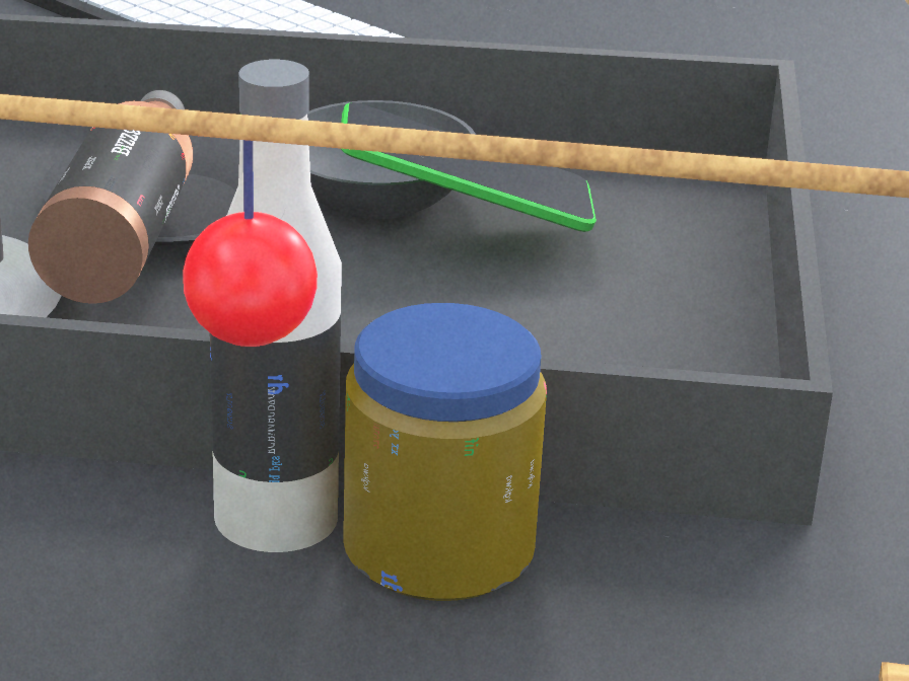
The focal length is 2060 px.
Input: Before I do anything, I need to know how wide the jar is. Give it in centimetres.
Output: 8.7 centimeters.
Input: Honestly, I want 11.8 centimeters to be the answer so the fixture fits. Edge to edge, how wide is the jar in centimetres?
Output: 8.7 centimeters.
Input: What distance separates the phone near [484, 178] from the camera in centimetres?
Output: 118.5 centimeters.
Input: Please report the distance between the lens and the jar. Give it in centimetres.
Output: 88.9 centimeters.
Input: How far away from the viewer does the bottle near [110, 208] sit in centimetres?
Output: 109.9 centimeters.
